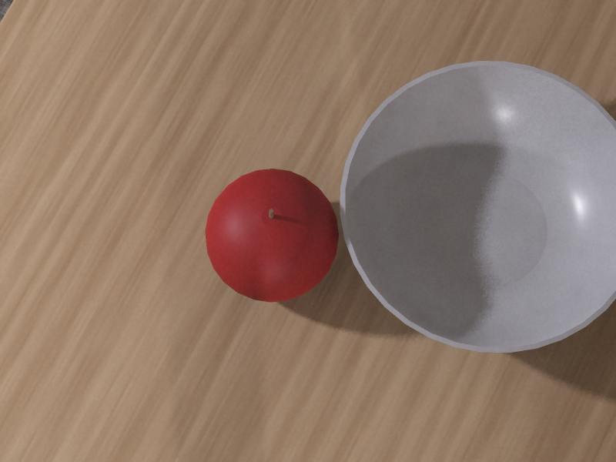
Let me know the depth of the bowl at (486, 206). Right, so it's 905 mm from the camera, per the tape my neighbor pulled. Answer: Depth: 905 mm.
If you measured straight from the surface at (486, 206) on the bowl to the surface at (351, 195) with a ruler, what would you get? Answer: Straight line: 68 mm.
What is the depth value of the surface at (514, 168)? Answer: Depth: 910 mm.
